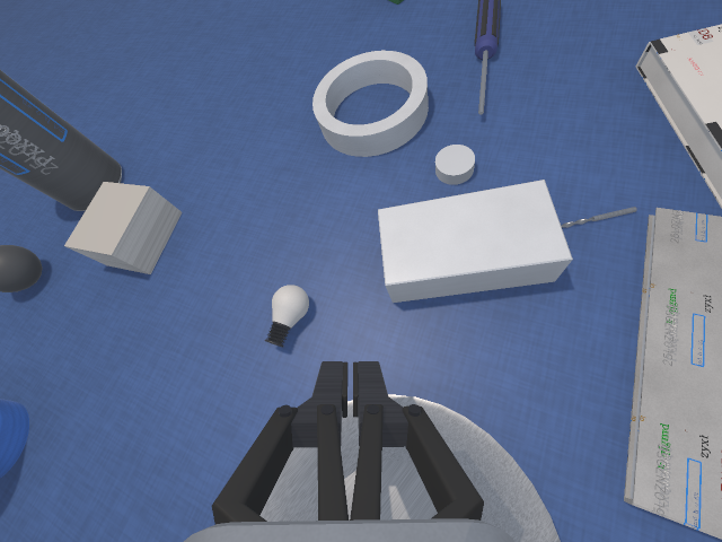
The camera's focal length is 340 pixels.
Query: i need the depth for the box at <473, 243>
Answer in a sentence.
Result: The camera is separated from the box at <473, 243> by 204 mm.
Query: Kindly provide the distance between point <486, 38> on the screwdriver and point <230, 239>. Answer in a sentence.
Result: The Euclidean distance from point <486, 38> on the screwdriver to point <230, 239> measures 279 mm.
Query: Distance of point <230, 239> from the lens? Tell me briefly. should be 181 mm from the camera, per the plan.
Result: Measured from the camera, point <230, 239> is 292 mm away.
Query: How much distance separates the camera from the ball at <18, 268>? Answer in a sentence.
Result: Relative to the camera, the ball at <18, 268> sits at a depth of 297 mm.
